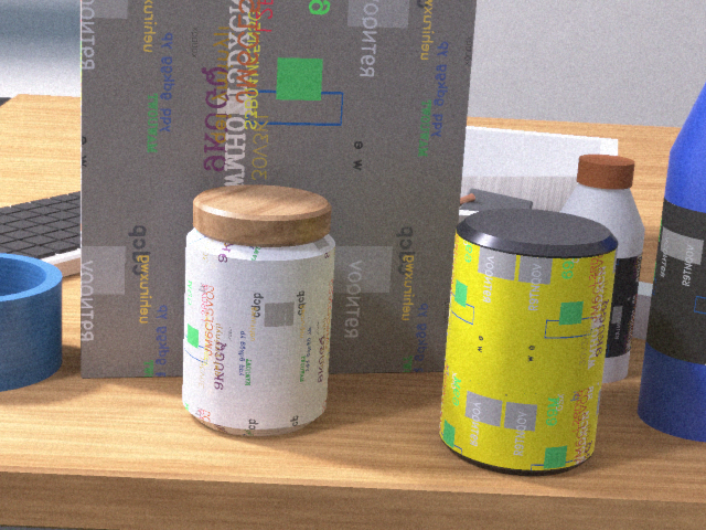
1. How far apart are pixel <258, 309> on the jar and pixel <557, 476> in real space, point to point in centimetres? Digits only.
15.7
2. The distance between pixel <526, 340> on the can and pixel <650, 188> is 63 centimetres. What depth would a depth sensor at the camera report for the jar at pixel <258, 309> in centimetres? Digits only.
56.3
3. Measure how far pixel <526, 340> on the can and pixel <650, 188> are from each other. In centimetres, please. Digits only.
63
